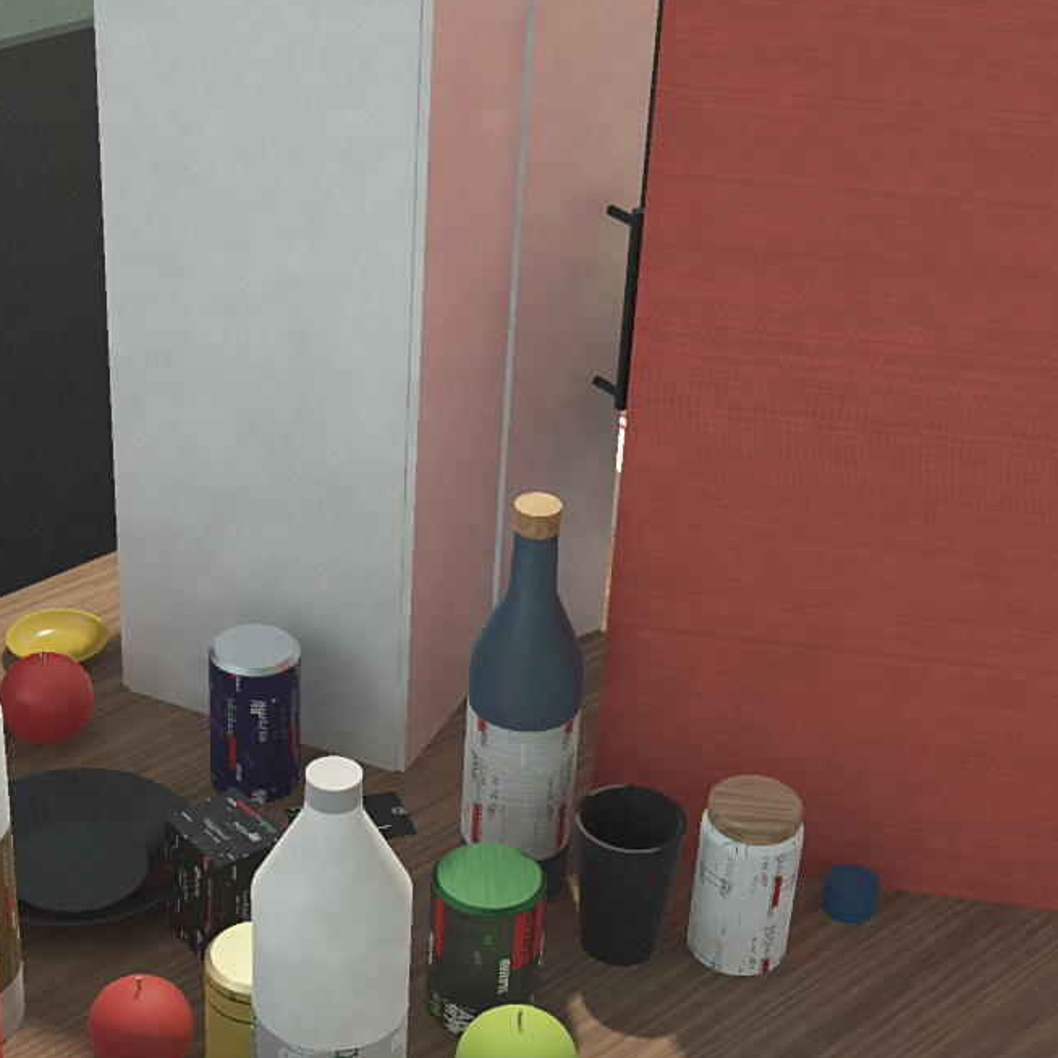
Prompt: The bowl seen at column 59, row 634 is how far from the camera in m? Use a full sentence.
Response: The camera sees the bowl seen at column 59, row 634 at a depth of 1.89 m.

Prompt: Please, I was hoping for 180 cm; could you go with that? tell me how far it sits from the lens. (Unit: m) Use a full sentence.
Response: The range from the camera to the bowl seen at column 59, row 634 is 1.89 m.

